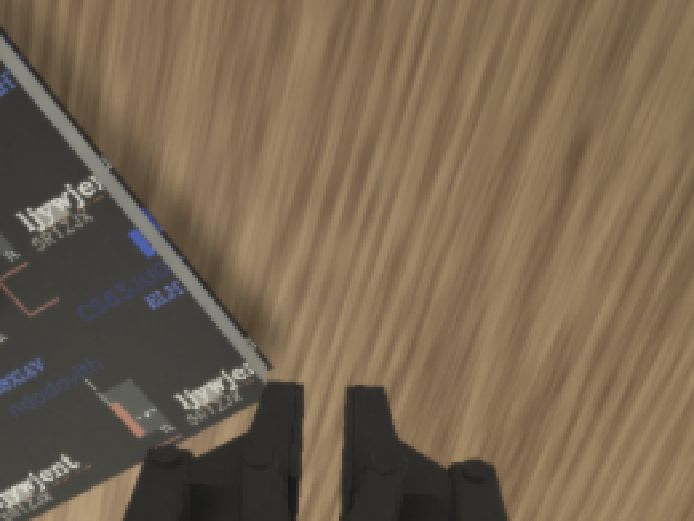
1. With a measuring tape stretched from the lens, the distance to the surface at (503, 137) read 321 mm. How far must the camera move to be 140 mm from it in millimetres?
That comes to 181 mm.
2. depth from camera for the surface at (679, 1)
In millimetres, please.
Depth: 299 mm.
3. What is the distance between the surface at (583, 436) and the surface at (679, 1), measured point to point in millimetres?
I get 182 mm.
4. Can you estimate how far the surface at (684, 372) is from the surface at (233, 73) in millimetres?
I get 214 mm.
